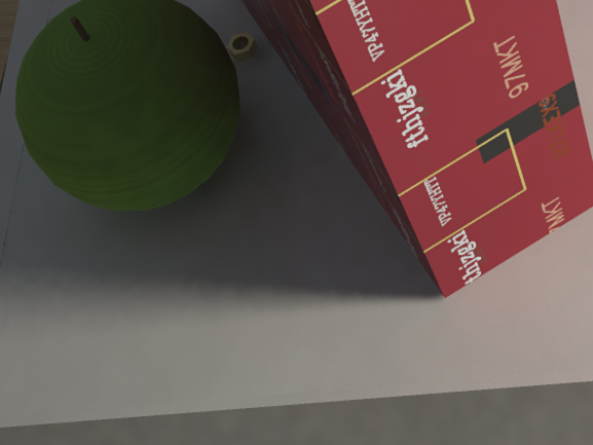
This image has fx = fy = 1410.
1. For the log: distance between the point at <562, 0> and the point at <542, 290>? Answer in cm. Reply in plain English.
Somewhere around 11.9 centimetres.
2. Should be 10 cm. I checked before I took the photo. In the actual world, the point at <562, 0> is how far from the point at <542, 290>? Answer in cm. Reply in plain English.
I'll go with the given 10 centimetres.
